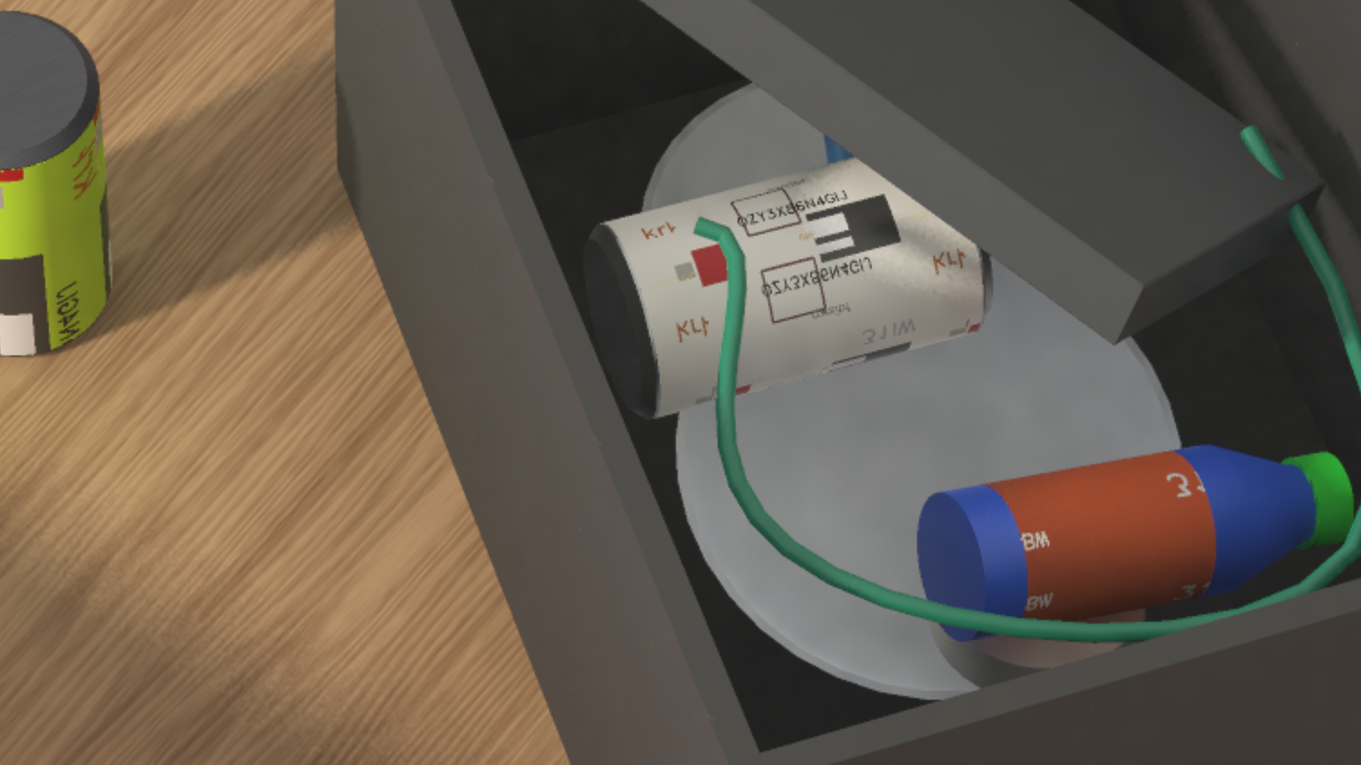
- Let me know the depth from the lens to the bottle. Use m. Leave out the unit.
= 2.13
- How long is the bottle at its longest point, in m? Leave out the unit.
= 0.14
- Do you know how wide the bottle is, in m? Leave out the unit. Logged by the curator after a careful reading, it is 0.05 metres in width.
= 0.05
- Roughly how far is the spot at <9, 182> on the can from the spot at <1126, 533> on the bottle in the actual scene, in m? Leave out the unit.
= 0.41
